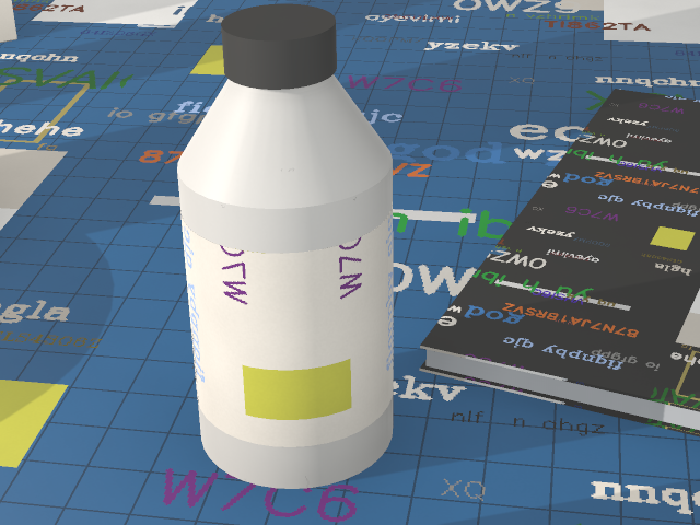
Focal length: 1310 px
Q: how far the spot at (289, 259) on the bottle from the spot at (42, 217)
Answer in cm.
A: 22.3 cm
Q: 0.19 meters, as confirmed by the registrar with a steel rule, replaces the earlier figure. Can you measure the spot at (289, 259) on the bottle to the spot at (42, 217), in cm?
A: 19 cm
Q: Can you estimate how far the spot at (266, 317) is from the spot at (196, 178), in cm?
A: 3.5 cm
